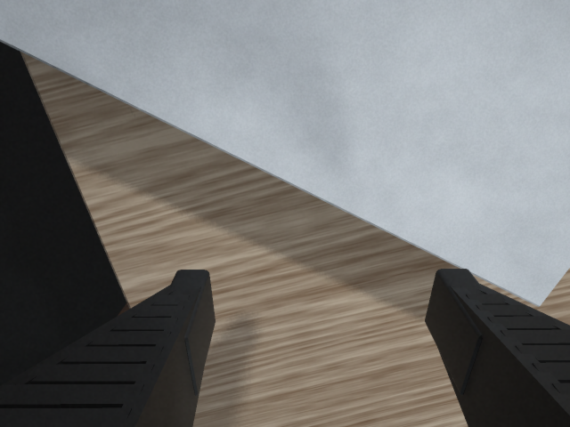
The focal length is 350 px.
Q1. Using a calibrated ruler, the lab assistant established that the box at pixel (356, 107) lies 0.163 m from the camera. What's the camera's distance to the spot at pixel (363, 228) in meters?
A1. 0.247

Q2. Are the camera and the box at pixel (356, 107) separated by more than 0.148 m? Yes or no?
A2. yes

